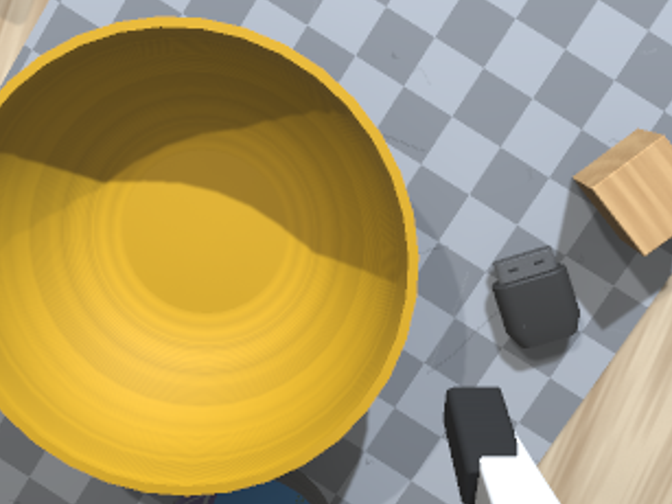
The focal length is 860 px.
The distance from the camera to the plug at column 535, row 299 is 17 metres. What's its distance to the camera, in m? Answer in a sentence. Roughly 0.29 metres. The 17 metres figure must have the wrong number or unit.
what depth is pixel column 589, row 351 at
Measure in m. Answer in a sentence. It's about 0.305 metres away.
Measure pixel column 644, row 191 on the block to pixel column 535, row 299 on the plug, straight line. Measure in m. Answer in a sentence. My estimate is 0.051 metres.
